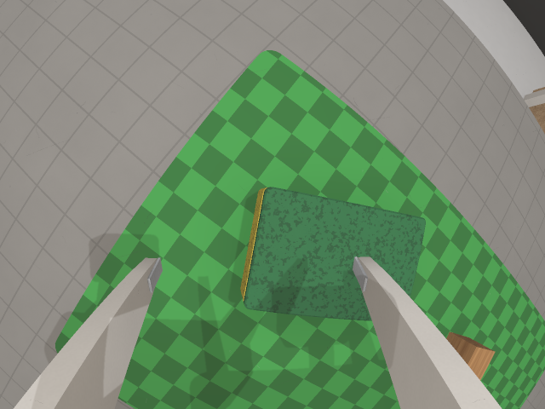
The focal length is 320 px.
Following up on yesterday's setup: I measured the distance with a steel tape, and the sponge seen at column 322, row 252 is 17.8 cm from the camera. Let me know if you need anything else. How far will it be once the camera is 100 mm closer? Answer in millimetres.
78
